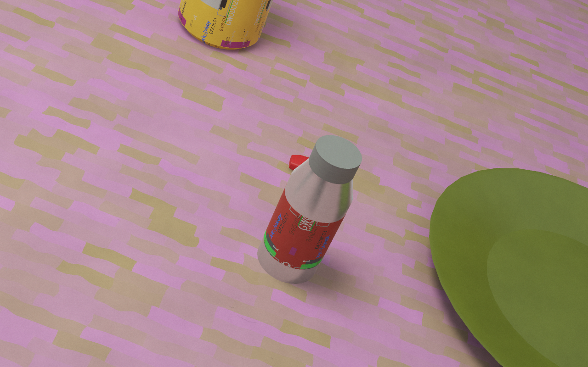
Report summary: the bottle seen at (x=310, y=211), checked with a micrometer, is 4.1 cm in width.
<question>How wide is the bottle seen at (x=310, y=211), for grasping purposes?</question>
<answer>4.1 cm</answer>
